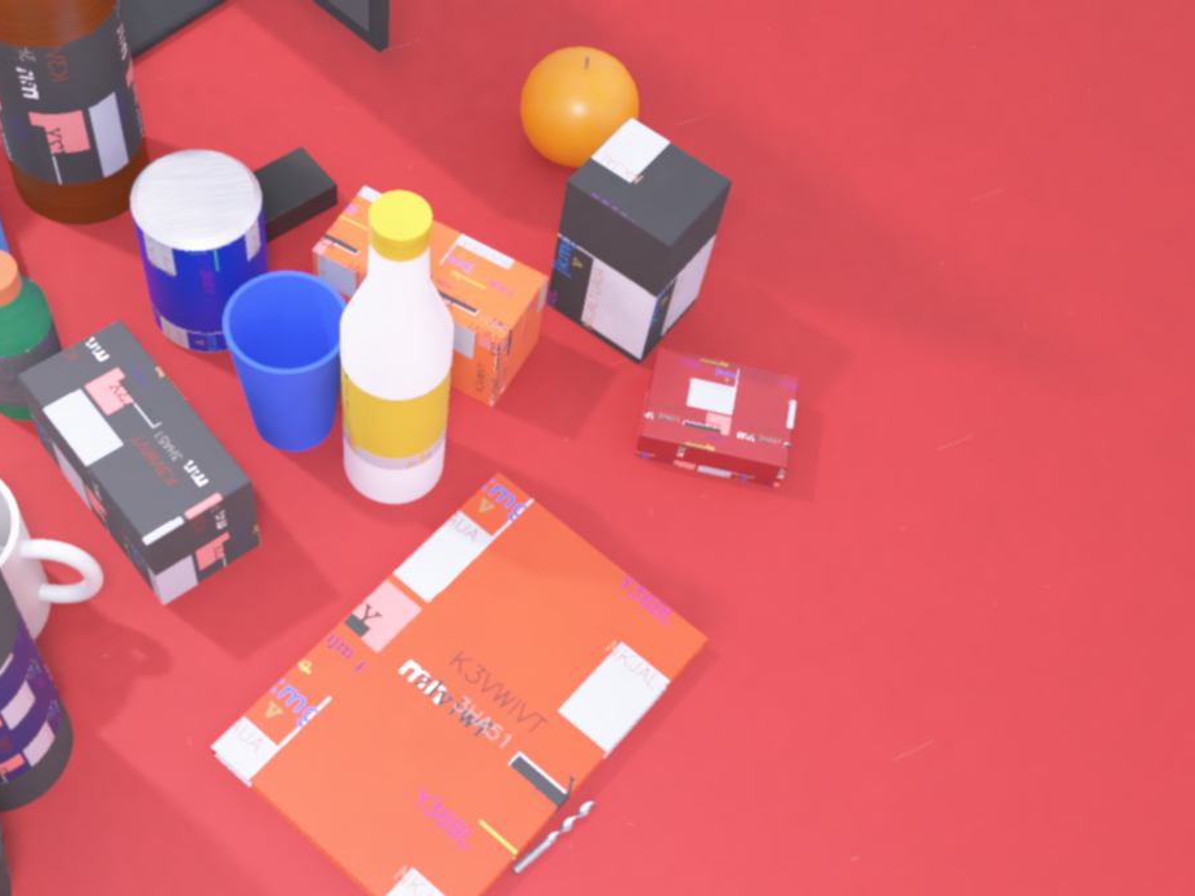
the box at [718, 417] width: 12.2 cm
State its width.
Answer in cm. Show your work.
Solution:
Actual size = 12.2 cm (given)
No estimate is needed, so the answer is 12.2 cm.
